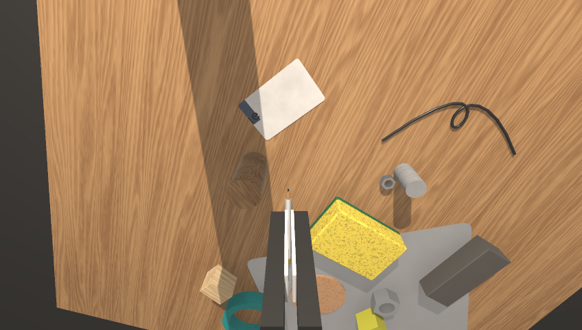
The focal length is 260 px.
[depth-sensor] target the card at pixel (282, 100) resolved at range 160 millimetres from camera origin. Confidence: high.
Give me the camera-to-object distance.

160 millimetres

